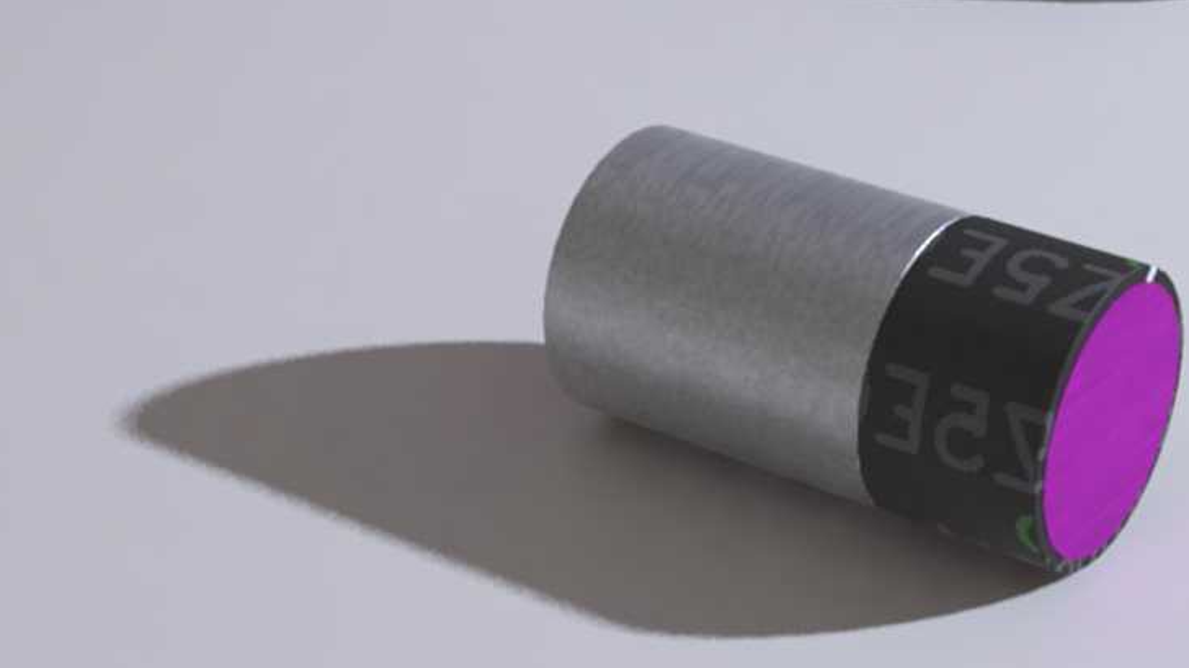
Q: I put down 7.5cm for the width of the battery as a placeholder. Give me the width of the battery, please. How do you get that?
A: Distance from the camera ~ 31.0 cm
Edge pixels: (812, 486), (909, 195)
Apparent span = sqrt((909 - 812)**2 + (486 - 195)**2) = 307 px
Focal length ~ 2960 px
Physical span = distance from the camera * apparent span / focal length = 31.0 * 307 / 2960 = 3.2 cm
